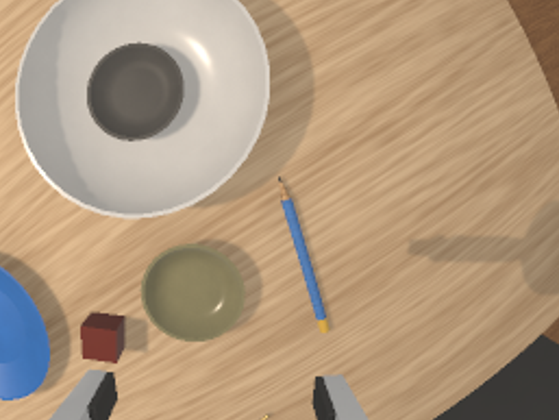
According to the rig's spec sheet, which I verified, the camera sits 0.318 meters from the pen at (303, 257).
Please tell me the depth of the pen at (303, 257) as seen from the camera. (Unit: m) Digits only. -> 0.318
